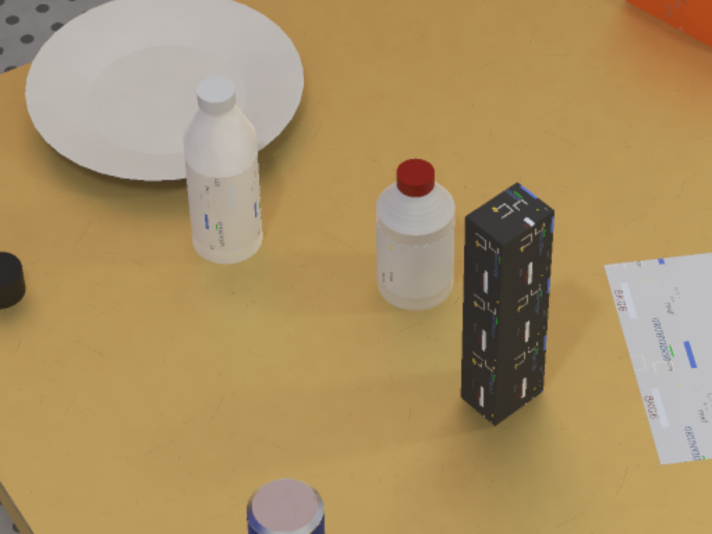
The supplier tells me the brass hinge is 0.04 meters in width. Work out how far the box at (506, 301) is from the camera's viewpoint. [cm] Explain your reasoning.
Physical size ~ 6.5 cm
Edge pixels: (463, 301), (547, 307)
Size in pixels = sqrt((547 - 463)**2 + (307 - 301)**2) = 84 px
Focal length ~ 2400 px
Depth = focal length * physical size / size in pixels = 2400 * 6.5 / 84 = 185.7 cm
